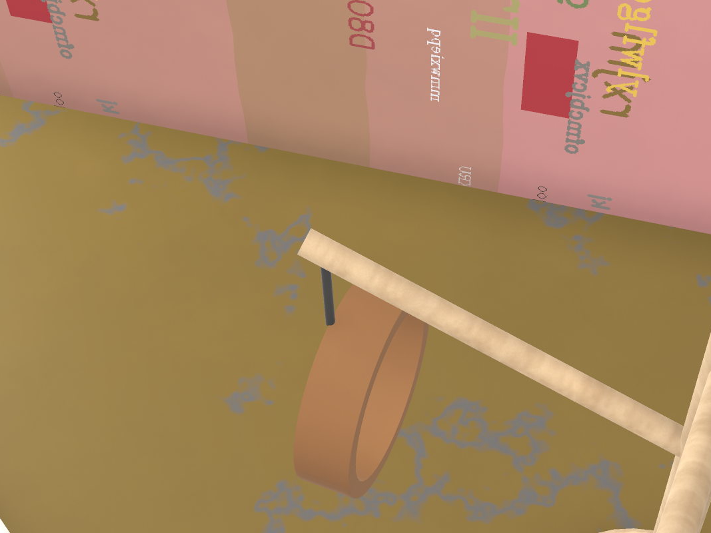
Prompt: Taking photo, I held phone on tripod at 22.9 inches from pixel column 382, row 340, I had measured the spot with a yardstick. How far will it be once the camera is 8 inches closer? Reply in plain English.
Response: It works out to 14.9 inches.

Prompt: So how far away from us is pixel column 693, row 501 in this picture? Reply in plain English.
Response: 16.9 inches from the camera.

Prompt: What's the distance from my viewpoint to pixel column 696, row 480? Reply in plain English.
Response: Depth: 17.3 inches.

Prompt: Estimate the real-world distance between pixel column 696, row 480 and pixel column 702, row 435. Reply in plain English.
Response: Straight line: 1 inch.

